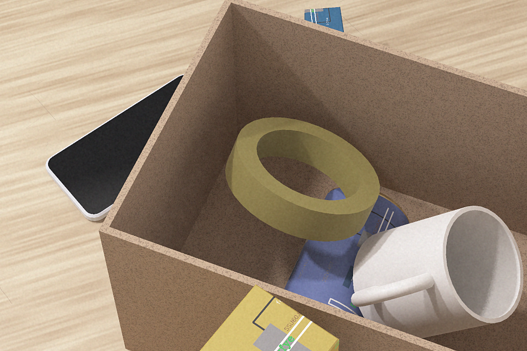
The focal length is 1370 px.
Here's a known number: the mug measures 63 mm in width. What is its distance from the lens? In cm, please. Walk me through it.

True span = 6.3 cm, as given
Edges: (423, 219), (447, 333)
Span in pixels = √((447 - 423)² + (333 - 219)²) = 116 px
Distance from the camera = focal length · true span / span in pixels = 1370 · 6.3 / 116 = 74.4 cm
